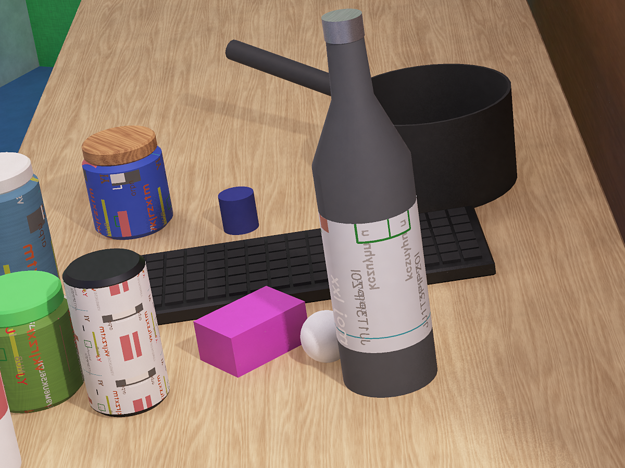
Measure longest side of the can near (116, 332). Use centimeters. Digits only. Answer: 13
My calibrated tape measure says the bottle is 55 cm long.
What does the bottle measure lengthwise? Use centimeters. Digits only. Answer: 55
